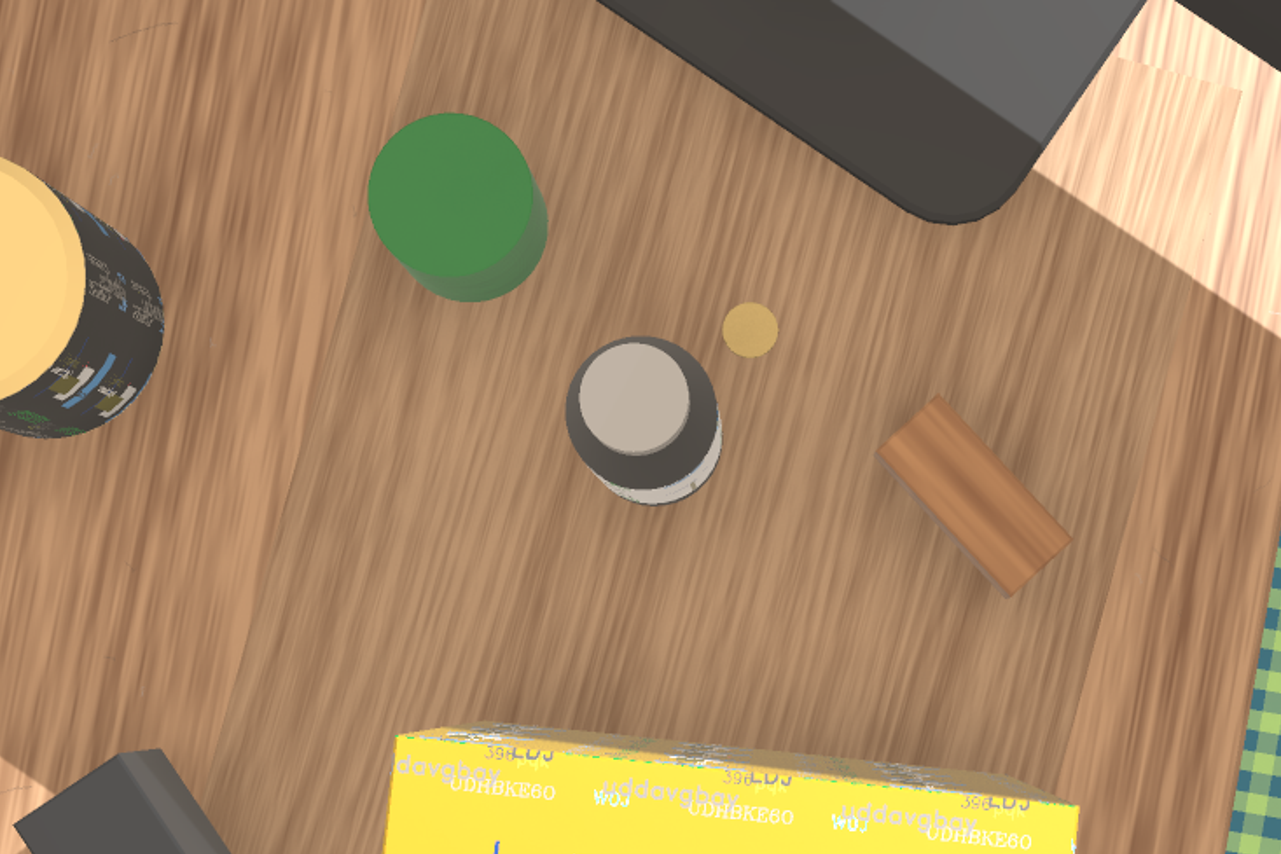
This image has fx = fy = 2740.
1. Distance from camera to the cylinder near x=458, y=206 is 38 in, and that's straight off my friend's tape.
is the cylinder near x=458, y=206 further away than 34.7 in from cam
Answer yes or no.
yes
